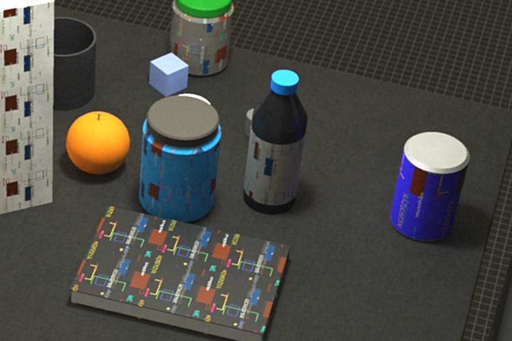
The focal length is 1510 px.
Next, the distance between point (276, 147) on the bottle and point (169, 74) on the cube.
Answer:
0.26 m.
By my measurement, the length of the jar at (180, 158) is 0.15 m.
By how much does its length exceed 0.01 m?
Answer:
0.14 m.
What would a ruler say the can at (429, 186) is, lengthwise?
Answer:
0.13 m.
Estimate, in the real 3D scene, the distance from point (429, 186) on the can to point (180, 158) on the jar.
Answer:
0.29 m.
